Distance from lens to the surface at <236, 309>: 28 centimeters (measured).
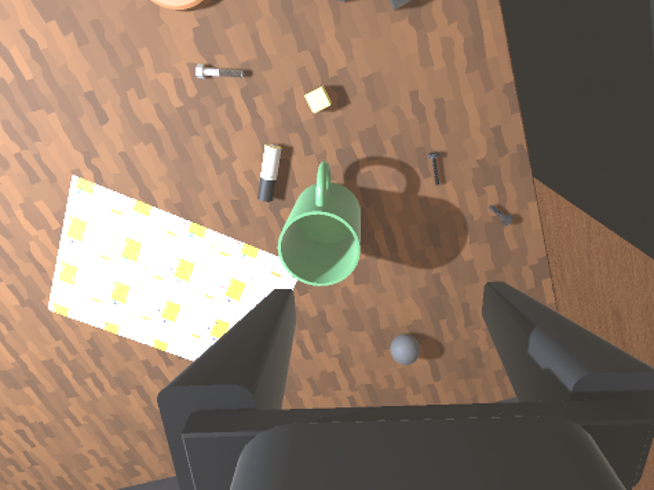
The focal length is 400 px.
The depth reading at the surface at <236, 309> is 28 centimeters.
